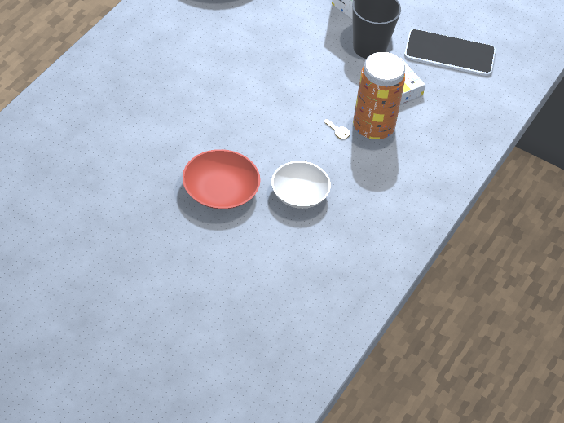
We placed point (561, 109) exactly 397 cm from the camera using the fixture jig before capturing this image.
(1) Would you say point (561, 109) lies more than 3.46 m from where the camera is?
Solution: yes
